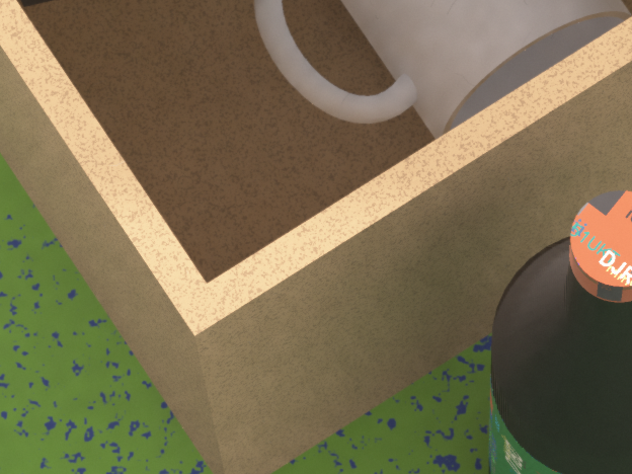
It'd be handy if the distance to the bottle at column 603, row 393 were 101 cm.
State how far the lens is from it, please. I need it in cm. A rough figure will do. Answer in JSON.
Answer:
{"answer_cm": 138}
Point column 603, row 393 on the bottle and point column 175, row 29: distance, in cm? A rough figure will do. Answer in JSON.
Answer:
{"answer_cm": 33}
